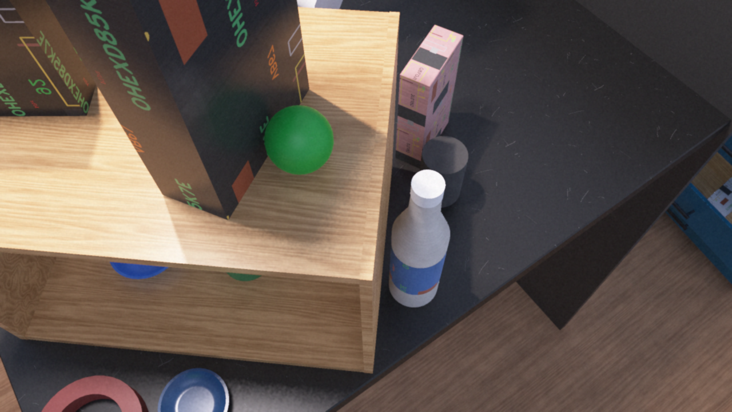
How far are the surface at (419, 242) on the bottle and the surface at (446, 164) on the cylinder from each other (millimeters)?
170 millimetres.
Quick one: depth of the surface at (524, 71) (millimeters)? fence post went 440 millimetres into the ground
894 millimetres.
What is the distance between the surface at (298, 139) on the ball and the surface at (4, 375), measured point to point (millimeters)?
1574 millimetres.
